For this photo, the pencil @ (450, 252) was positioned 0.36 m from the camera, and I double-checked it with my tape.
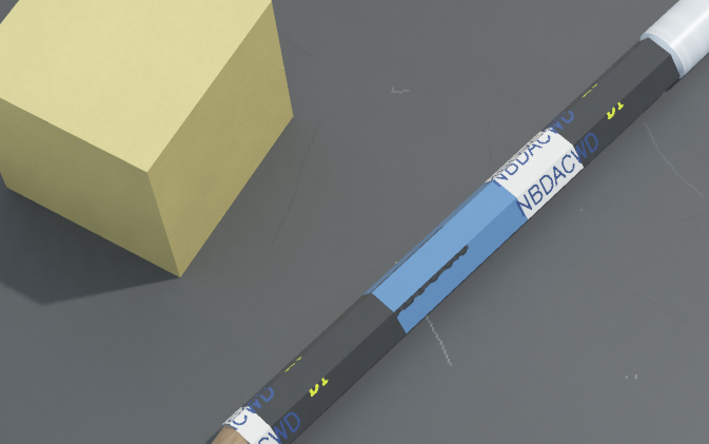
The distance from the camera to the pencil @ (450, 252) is 0.36 m.
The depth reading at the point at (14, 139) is 0.361 m.
